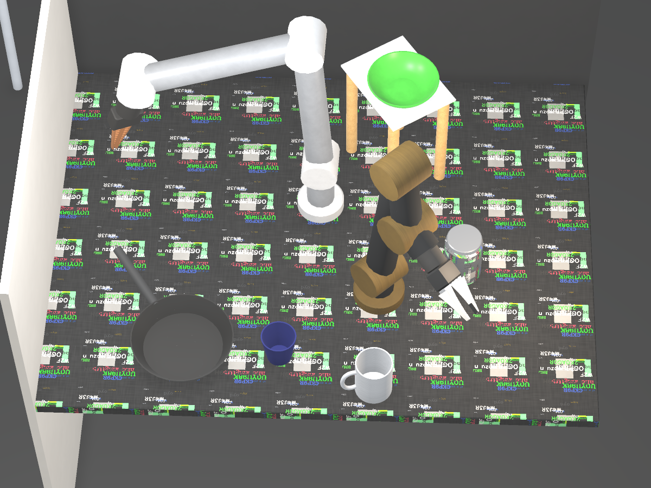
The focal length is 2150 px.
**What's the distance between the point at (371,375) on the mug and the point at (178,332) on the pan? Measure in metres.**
0.47 meters

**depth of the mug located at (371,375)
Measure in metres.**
4.97 meters

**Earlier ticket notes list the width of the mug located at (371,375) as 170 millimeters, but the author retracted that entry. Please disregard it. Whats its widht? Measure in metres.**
0.1 meters

